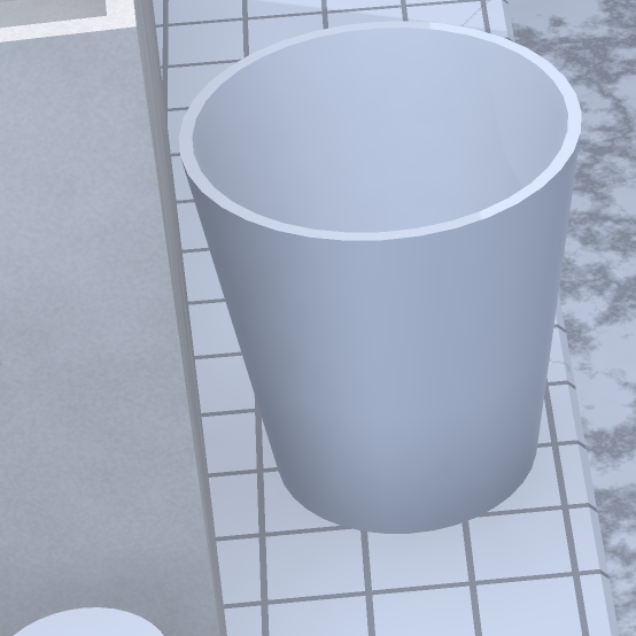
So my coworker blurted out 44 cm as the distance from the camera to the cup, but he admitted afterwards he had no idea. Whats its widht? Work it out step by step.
Distance ≈ 65.7 cm
Opposite edges: (234, 324), (567, 221)
Span in the image = √((567 - 234)² + (324 - 221)²) = 349 px
Focal length ≈ 2940 px
True span = distance · span in the image / focal length = 65.7 · 349 / 2940 = 7.8 cm
